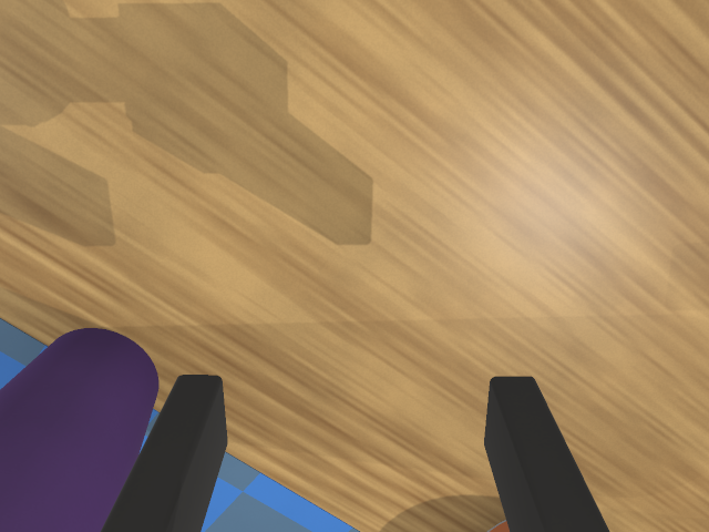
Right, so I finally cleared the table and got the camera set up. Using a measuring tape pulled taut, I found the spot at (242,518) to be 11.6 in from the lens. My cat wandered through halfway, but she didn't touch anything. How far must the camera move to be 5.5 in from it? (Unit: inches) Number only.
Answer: 6.1
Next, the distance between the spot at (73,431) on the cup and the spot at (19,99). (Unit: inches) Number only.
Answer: 4.5
